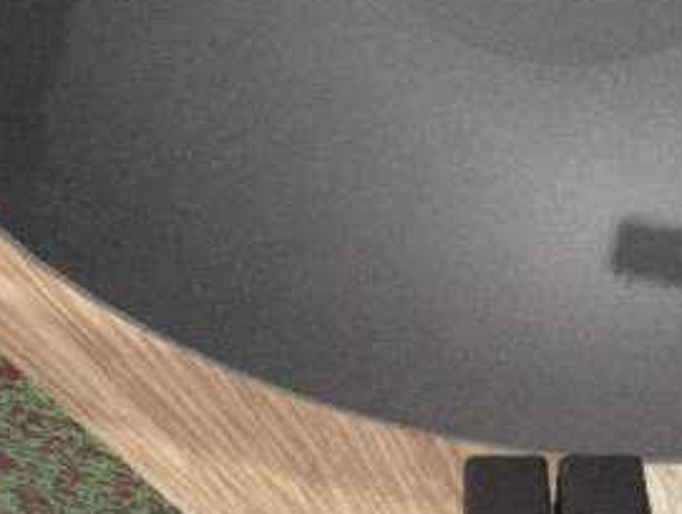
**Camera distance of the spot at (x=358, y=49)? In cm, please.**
Somewhere near 20.6 cm.

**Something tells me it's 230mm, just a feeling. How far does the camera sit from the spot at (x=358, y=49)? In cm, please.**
About 20.6 cm from the camera.

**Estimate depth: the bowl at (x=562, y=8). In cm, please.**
Around 18.6 cm.

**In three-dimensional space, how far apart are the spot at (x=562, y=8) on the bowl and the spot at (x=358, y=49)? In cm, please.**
roughly 4.4 cm

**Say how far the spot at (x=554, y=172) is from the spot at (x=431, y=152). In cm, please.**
Looks like 2.7 cm.

